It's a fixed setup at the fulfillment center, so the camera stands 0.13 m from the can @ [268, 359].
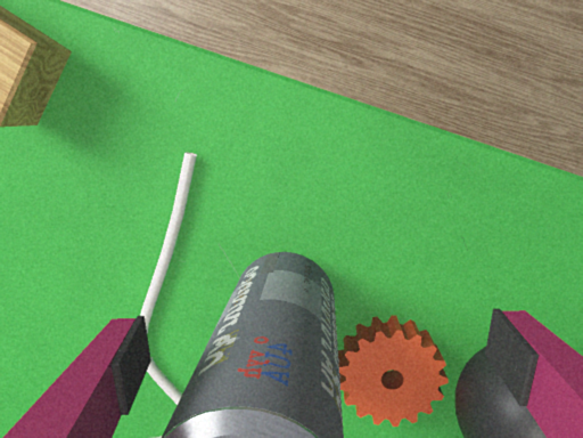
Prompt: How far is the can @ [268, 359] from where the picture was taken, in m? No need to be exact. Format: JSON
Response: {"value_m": 0.13}

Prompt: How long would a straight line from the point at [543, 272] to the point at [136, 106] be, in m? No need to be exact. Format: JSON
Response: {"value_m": 0.23}

